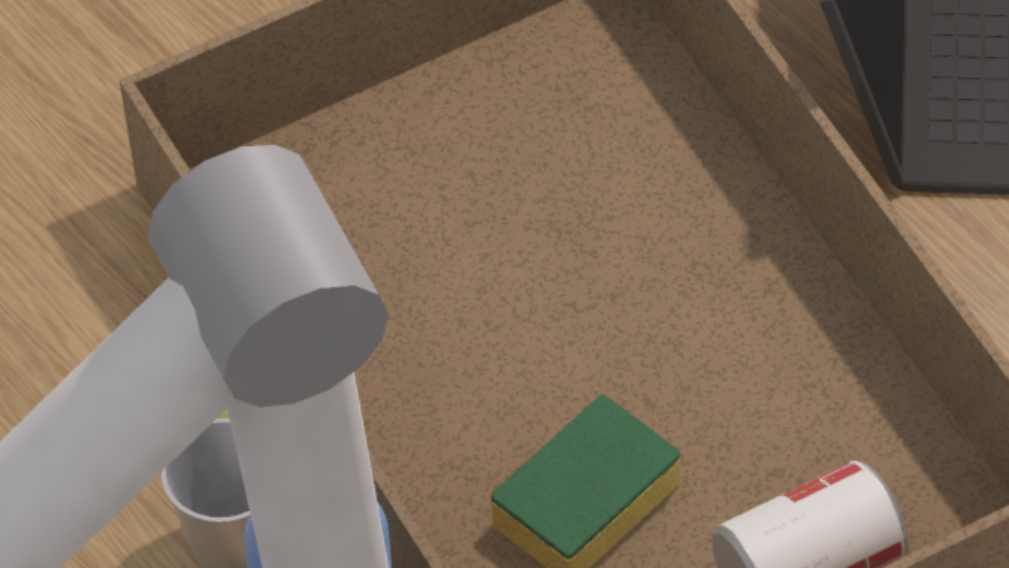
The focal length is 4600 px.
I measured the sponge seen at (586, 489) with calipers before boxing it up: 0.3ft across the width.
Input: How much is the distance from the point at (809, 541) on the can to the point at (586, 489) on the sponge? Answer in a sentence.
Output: The vector from the point at (809, 541) on the can to the point at (586, 489) on the sponge has a length of 0.6ft.
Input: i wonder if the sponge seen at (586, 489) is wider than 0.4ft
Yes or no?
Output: no
